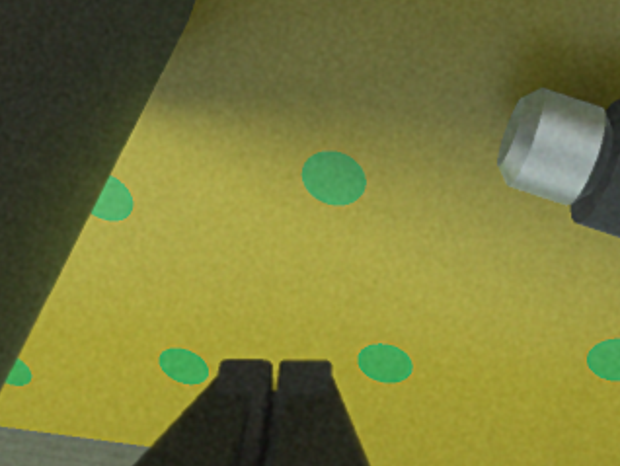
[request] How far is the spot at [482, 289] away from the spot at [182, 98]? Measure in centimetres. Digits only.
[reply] 6.6
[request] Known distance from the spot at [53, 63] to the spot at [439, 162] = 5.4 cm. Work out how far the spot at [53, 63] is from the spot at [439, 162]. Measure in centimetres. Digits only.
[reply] 5.4
